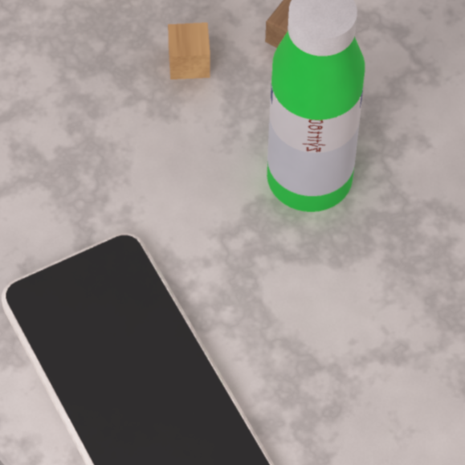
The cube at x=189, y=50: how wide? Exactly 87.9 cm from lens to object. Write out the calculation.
Depth ≈ 87.9 cm (your figure)
Opposite edges: (168, 51), (208, 50)
Size in pixels = √((208 - 168)² + (51 - 50)²) = 40 px
Focal length ≈ 2140 px
Physical size = depth × size in pixels / focal length = 87.9 × 40 / 2140 = 1.6 cm
